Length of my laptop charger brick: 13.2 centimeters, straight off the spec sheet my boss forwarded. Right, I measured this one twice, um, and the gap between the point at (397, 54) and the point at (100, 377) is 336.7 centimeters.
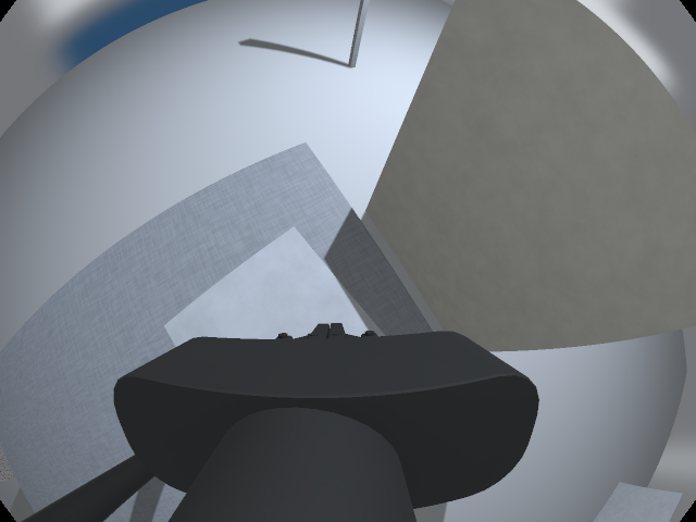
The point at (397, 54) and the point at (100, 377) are 336.7 centimeters apart.
